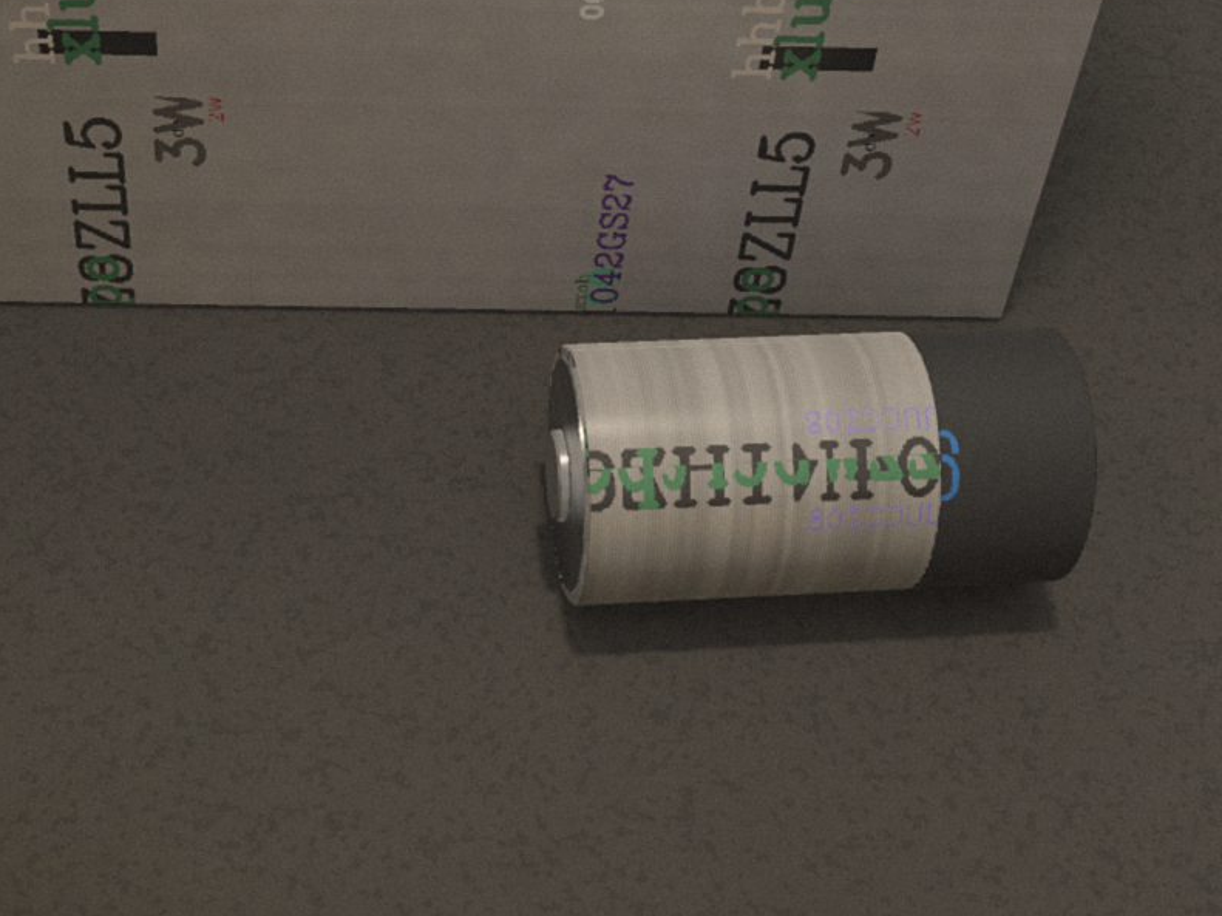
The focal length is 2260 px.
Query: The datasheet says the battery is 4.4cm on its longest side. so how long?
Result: 4.4cm end to end.
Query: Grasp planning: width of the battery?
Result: 2.1cm wide.
